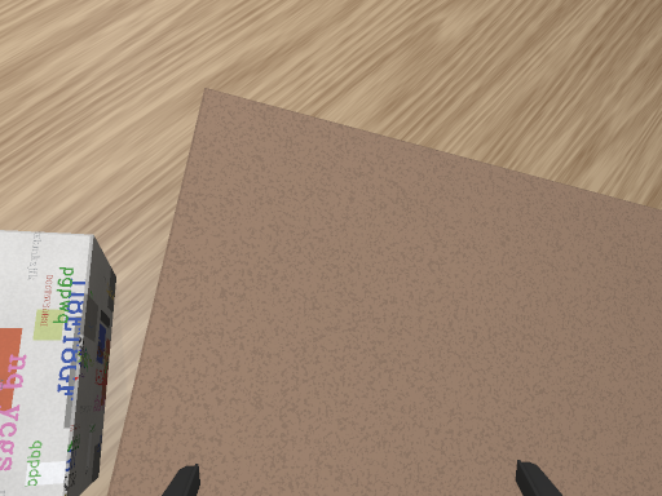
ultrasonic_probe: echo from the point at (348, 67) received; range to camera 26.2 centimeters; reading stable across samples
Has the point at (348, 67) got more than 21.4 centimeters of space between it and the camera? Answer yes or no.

yes

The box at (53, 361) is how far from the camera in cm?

about 13.5 centimeters

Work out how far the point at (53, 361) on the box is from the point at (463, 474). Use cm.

about 12.2 centimeters

